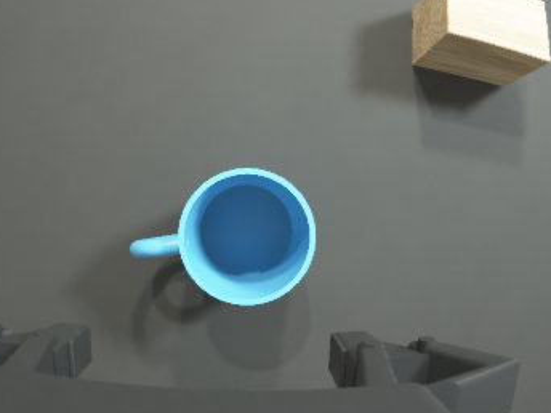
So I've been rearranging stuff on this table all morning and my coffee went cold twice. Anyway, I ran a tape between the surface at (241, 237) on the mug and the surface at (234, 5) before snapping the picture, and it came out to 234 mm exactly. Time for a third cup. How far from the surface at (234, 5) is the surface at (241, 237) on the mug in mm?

234 mm

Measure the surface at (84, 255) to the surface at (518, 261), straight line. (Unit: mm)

455 mm

